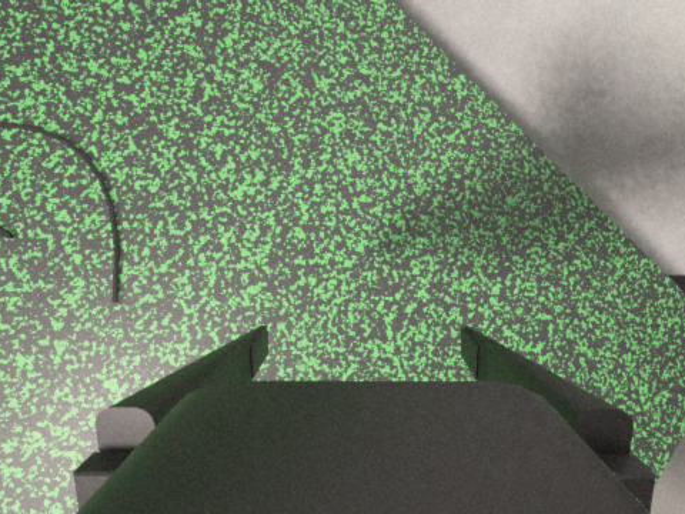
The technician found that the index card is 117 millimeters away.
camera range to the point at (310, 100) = 265 millimeters
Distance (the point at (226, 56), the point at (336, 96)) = 83 millimeters
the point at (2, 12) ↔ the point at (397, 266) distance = 313 millimeters
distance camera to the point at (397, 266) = 262 millimeters
